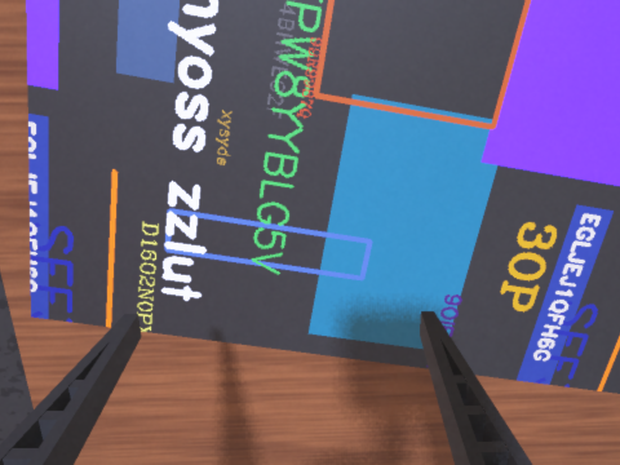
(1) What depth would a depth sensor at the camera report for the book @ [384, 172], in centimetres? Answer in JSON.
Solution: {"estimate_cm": 19.8}
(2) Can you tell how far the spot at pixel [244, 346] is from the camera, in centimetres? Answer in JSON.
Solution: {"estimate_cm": 23.7}
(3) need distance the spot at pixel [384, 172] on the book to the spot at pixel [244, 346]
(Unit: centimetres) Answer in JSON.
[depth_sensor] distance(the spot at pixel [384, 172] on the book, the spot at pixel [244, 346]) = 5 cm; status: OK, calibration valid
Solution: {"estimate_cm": 5}
